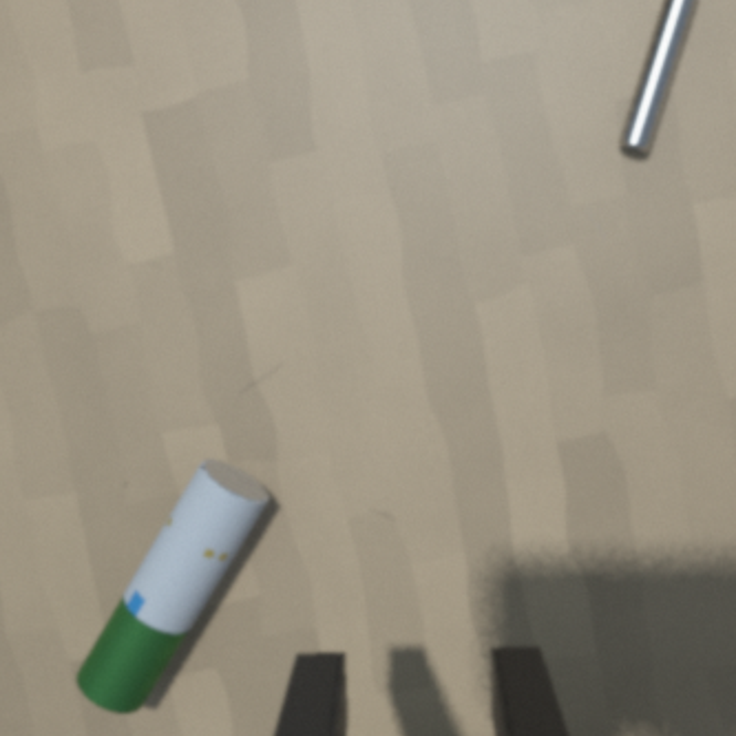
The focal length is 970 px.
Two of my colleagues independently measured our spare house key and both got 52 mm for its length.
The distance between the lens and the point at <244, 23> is 183 mm.
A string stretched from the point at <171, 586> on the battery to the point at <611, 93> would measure 120 mm.
